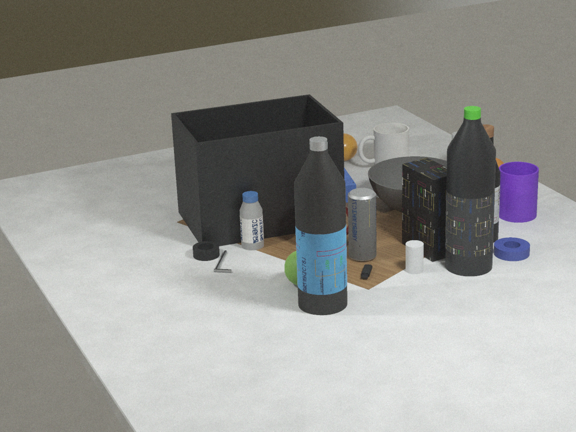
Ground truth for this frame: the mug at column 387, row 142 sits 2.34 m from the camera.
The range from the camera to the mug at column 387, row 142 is 2.34 m.
